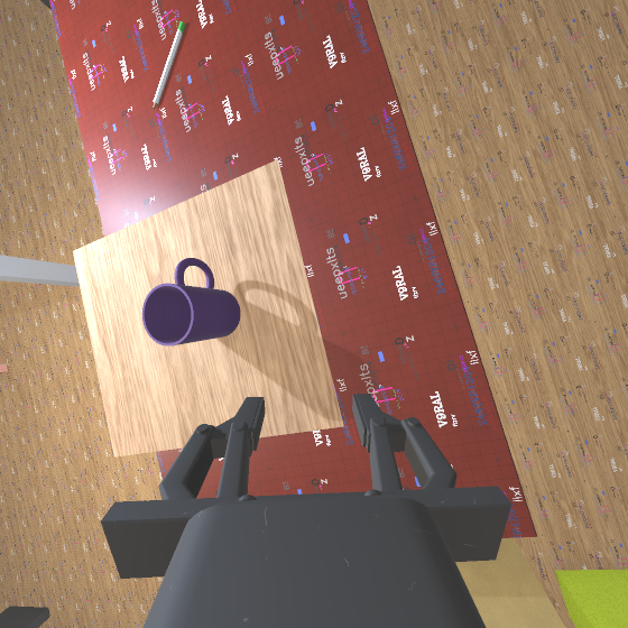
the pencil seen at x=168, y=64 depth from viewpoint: 15 inches
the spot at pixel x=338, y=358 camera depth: 12.8 inches
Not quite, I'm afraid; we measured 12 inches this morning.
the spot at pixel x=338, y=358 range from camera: 12 inches
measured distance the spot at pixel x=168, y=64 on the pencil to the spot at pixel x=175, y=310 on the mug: 14.3 inches
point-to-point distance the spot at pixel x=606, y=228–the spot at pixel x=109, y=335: 56.2 inches
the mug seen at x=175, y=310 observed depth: 12.2 inches
